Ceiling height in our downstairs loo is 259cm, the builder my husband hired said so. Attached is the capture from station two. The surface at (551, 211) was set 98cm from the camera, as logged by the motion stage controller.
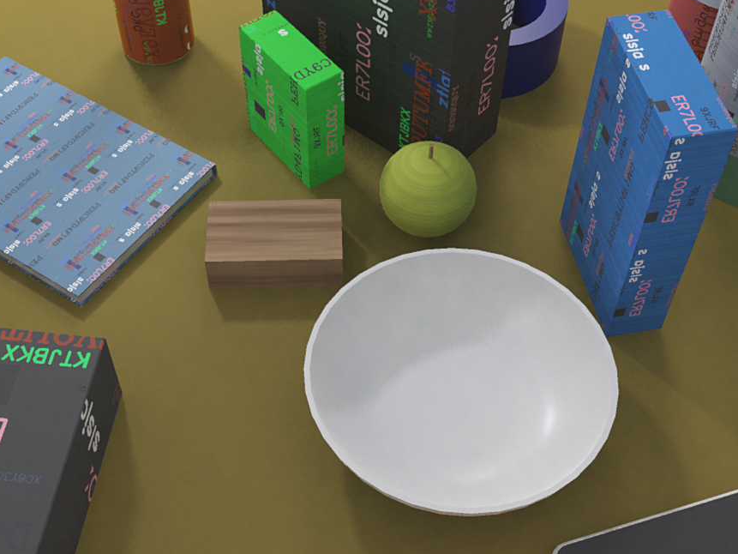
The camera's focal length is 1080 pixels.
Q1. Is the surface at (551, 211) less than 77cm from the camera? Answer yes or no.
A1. No

